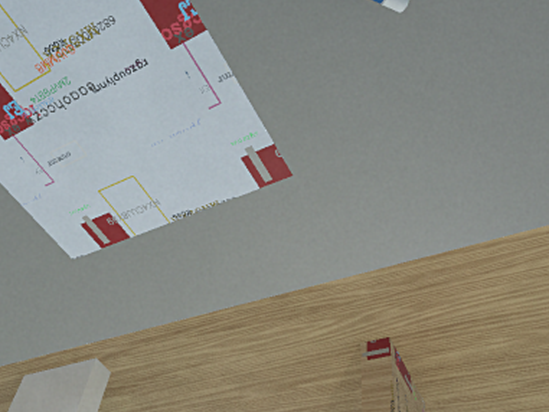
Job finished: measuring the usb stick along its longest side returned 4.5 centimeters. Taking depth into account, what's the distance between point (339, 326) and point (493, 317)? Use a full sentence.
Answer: Measured in 3D, the distance from point (339, 326) to point (493, 317) is 37.2 centimeters.
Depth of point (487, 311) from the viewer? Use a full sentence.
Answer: Measured from the camera, point (487, 311) is 150.9 centimeters away.
